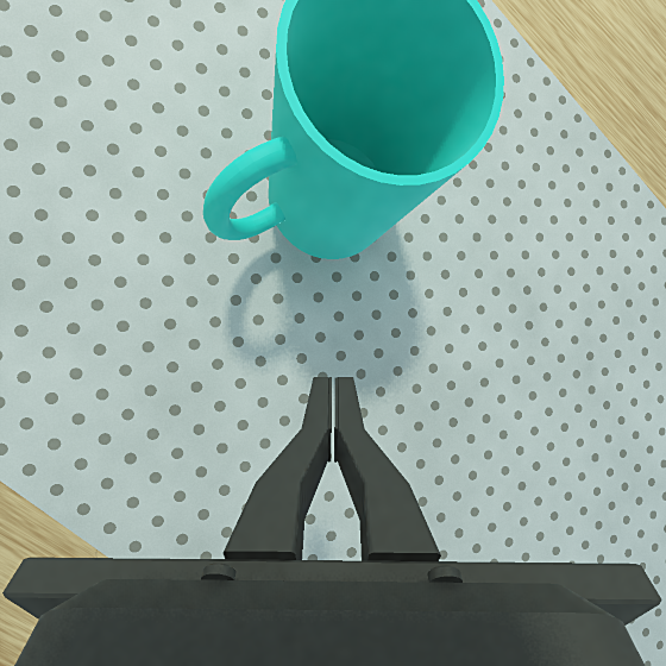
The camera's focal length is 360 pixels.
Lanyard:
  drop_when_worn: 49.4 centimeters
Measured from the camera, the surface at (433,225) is 23.2 centimeters away.
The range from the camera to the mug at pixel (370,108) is 18.2 centimeters.
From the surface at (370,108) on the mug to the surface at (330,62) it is 3.7 centimeters.
